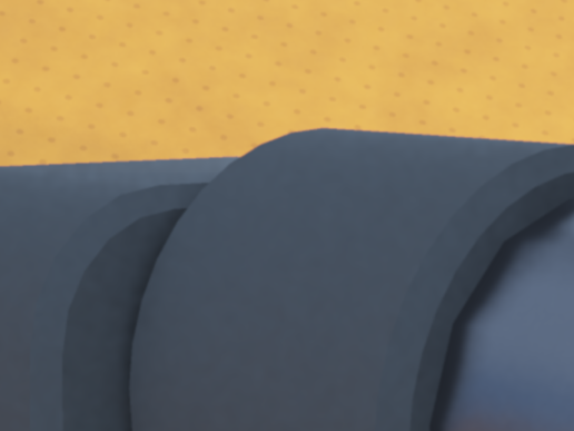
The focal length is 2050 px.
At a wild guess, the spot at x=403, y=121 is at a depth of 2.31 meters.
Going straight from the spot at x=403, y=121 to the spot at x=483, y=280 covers 1.57 meters.
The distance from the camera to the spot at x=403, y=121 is 1.82 meters.
